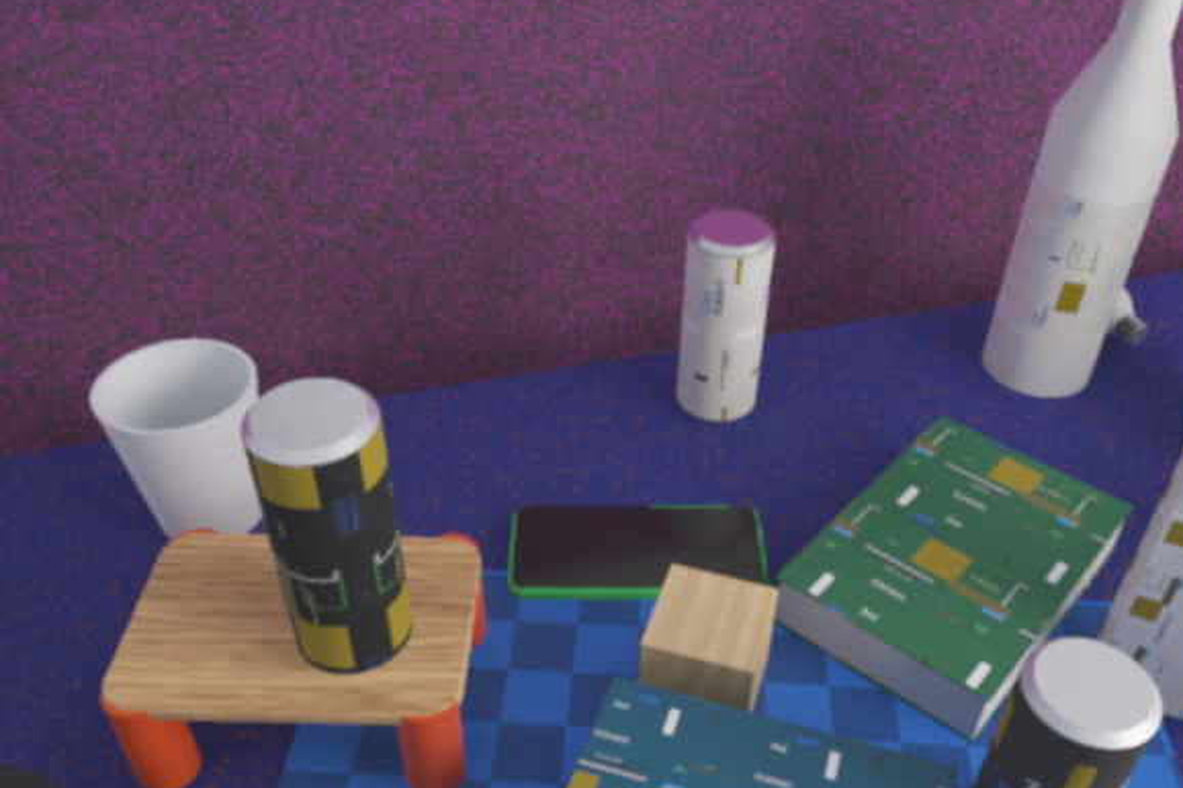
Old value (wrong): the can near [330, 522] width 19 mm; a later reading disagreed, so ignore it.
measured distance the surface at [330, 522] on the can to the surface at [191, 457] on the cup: 199 mm
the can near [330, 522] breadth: 49 mm
